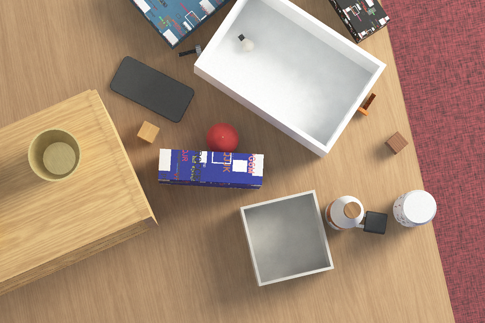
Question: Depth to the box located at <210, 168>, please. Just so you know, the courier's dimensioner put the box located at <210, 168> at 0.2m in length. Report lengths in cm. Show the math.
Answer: Physical size = 20.0 cm (your figure)
Edge pixels: (159, 166), (262, 172)
Size in the image = sqrt((262 - 159)^2 + (172 - 166)^2) = 103 px
Focal length: about 1550 px
Depth = focal length * physical size / size in the image = 1550 * 20.0 / 103 = 301.0 cm
